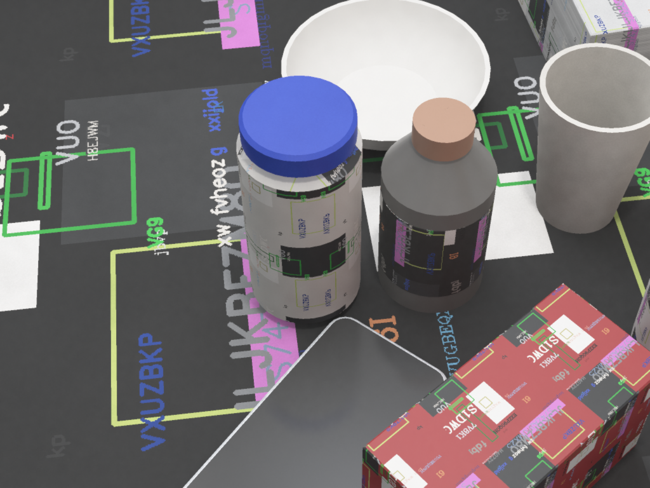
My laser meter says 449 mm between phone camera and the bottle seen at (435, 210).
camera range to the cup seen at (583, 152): 478 mm
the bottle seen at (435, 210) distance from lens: 449 mm
